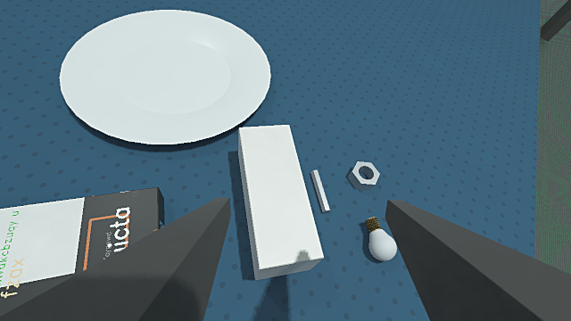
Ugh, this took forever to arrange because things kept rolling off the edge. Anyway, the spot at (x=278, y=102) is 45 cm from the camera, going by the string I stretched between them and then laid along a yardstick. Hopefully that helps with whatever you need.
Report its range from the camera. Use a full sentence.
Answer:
Seen from the camera, the spot at (x=278, y=102) lies at a depth of 45 cm.
